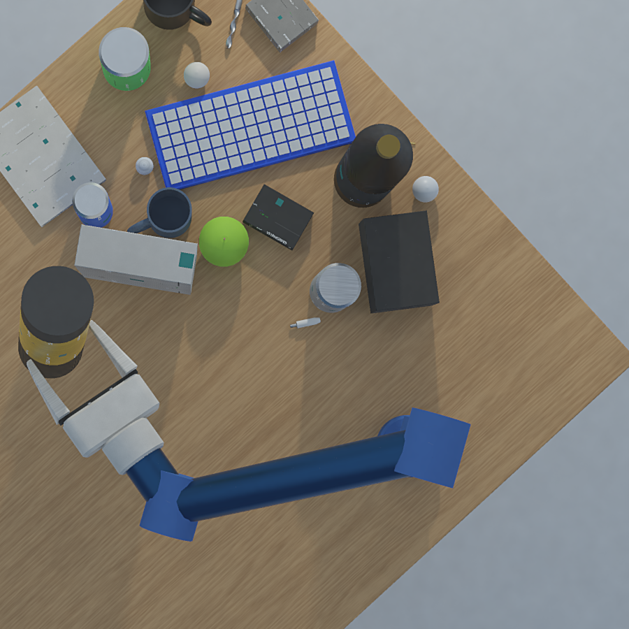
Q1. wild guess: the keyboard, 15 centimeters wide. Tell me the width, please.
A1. That'd be about 13 centimeters.

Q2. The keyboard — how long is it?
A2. It measures roughly 30 centimeters.

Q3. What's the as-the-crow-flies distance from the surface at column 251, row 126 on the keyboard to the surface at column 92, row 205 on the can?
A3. About 30 centimeters apart.

